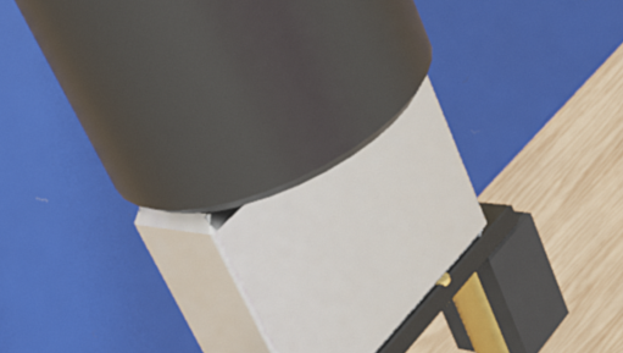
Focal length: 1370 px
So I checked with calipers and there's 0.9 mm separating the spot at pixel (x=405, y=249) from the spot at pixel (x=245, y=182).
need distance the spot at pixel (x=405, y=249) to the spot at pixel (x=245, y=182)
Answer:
0.9 mm can't be right. It looks like about 61 mm.
